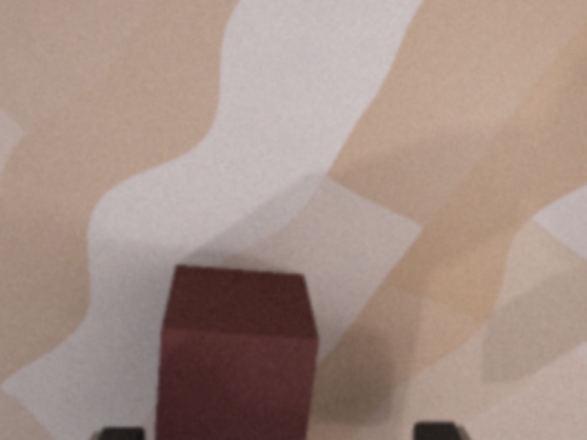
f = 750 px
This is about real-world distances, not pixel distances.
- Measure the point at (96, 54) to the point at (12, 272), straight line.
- approx. 57 millimeters
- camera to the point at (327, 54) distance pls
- approx. 173 millimeters
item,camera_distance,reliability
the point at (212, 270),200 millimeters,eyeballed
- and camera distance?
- approx. 184 millimeters
